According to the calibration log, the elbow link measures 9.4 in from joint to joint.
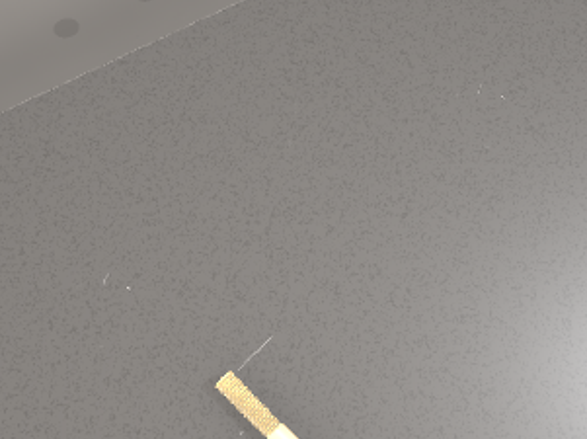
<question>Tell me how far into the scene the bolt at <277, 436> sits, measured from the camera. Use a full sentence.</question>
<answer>Along the camera's viewing axis, the bolt at <277, 436> is 7.7 in out.</answer>
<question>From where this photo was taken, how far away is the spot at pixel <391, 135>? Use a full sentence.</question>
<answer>The z-distance from the camera to the spot at pixel <391, 135> is 9.5 in.</answer>
